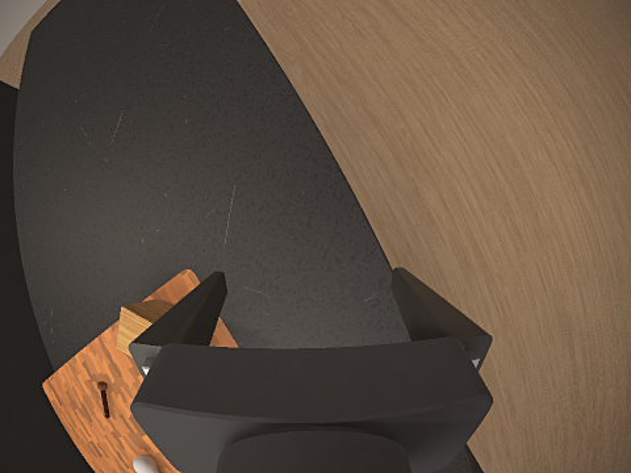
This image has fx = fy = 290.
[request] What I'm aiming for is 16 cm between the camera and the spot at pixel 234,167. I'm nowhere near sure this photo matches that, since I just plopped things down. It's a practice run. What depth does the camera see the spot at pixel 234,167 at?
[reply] 26.7 cm.
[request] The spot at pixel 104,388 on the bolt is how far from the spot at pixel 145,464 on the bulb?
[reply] 11.2 cm.
